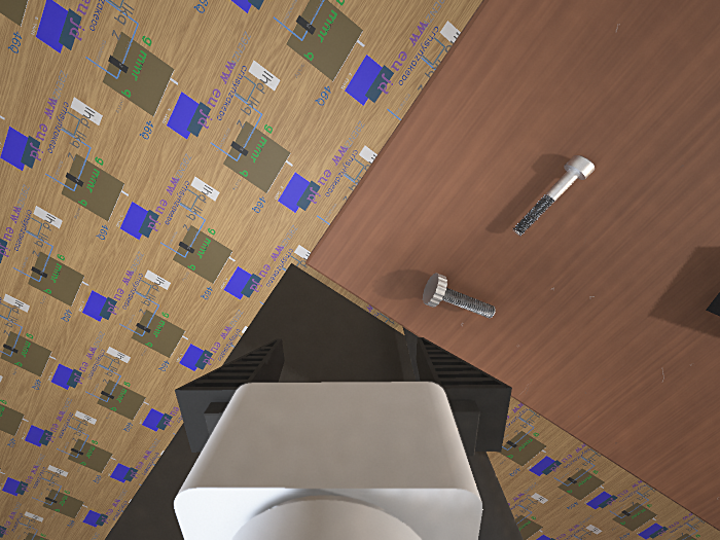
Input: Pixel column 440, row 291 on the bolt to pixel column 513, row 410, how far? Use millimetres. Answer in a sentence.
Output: From pixel column 440, row 291 on the bolt to pixel column 513, row 410 it is 1325 mm.
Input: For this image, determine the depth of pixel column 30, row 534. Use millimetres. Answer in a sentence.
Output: Seen from the camera, pixel column 30, row 534 lies at a depth of 1545 mm.
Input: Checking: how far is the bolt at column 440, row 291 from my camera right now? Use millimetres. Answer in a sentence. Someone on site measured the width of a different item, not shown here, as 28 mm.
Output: Measured from the camera, the bolt at column 440, row 291 is 211 mm away.
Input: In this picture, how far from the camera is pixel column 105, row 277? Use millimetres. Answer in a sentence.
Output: Measured from the camera, pixel column 105, row 277 is 1078 mm away.
